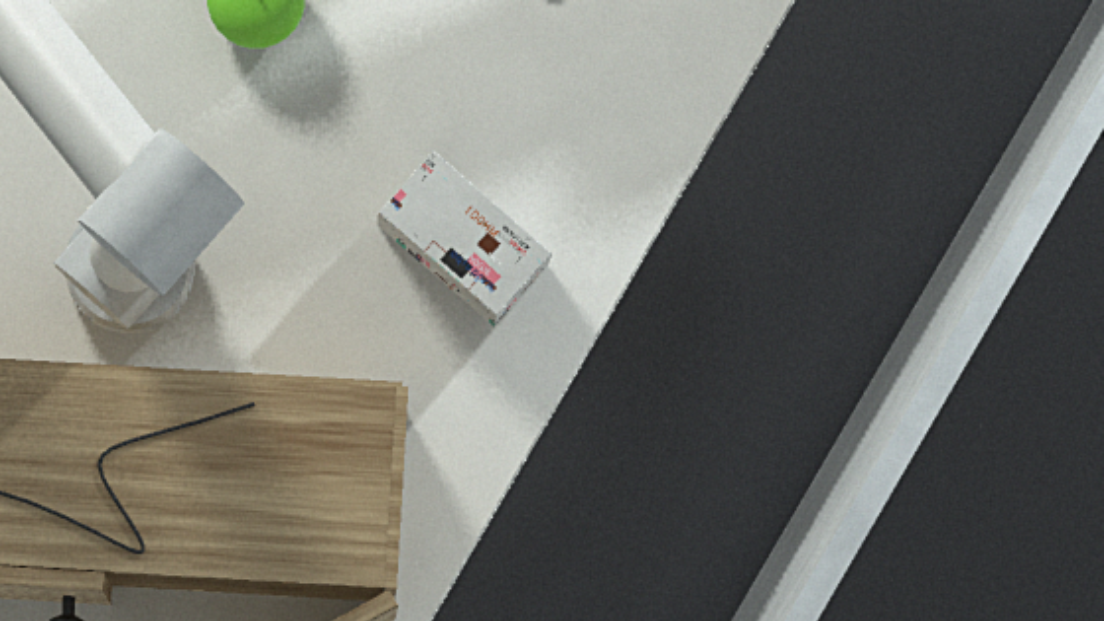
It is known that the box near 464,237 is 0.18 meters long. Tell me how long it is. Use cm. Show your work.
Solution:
Physical span: about 18.0 cm, as given
Answer: 18.0 cm
